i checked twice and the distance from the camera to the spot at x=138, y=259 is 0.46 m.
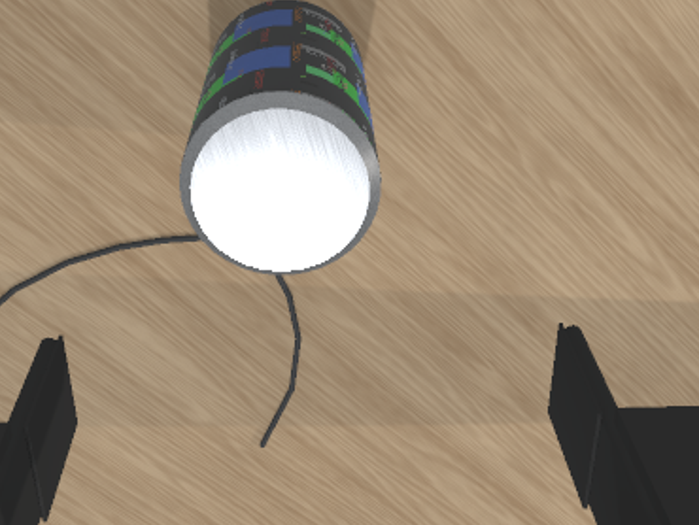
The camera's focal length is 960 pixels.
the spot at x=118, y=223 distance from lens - 0.45 m
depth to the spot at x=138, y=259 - 0.46 m
